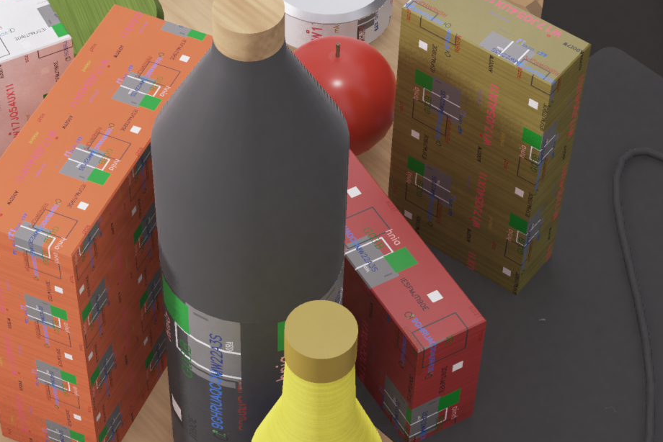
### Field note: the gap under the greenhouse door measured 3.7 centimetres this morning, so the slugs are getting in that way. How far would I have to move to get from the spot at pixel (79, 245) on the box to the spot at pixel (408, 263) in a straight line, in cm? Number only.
19.6

